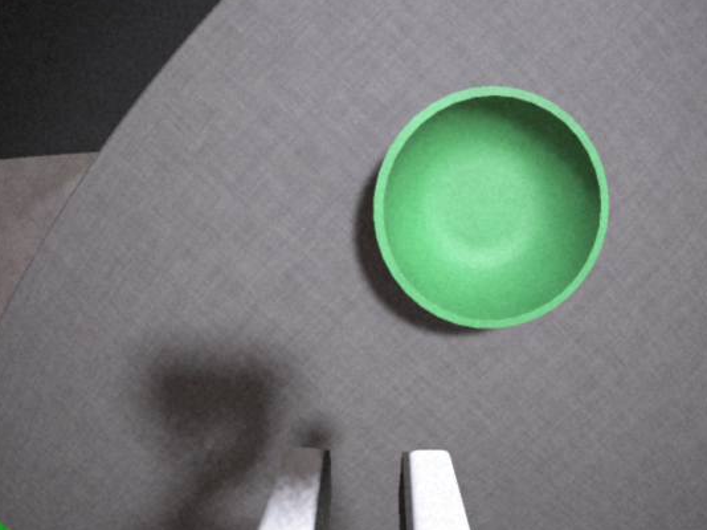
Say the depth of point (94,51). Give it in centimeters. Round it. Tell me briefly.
Around 57 centimetres.

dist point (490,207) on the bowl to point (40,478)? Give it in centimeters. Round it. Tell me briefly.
About 28 centimetres, straight-line.

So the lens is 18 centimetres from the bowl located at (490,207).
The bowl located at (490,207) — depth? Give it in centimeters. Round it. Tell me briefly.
The camera is 18 centimetres from the bowl located at (490,207).

